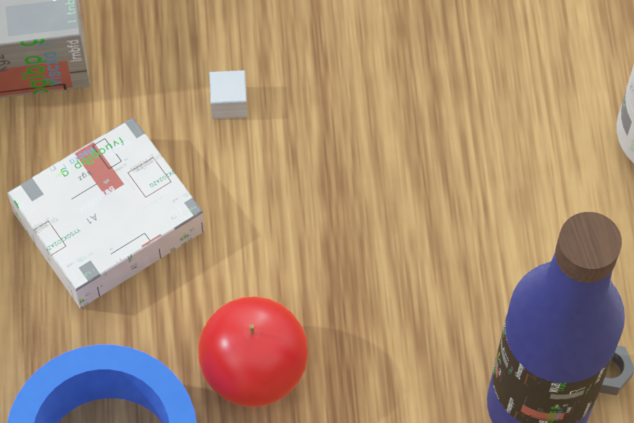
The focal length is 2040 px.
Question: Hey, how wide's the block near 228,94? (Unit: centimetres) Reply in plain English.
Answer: The width of the block near 228,94 is 2.2cm.

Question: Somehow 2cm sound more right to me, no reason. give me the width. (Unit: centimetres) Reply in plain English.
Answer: The width across the block near 228,94 works out to 2.2cm.

